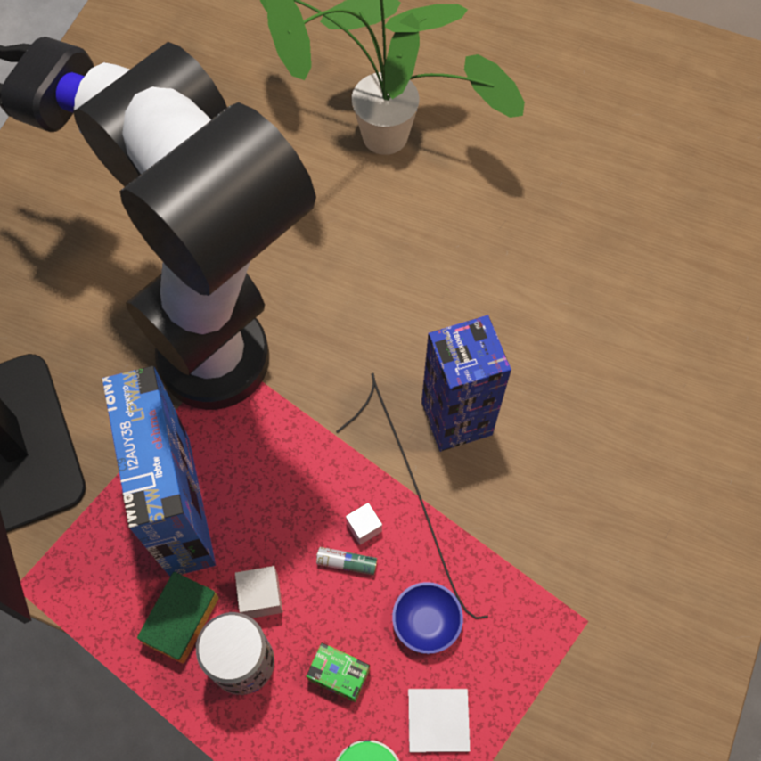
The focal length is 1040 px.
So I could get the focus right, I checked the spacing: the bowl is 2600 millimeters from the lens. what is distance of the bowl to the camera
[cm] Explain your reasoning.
Depth = 260.0 cm (given)
No estimate is needed, so the answer is 260.0 cm.
